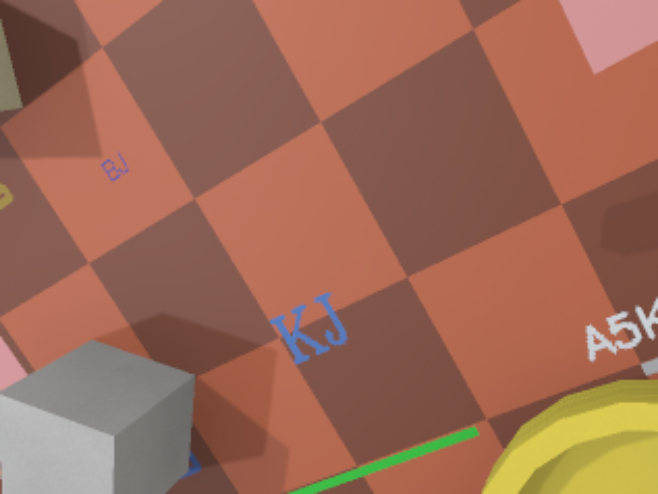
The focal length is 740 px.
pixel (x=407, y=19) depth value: 17.1 cm
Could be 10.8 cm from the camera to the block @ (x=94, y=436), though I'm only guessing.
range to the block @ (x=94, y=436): 20 cm
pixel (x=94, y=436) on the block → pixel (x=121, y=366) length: 3.1 cm
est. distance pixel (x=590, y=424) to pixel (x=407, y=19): 10.3 cm
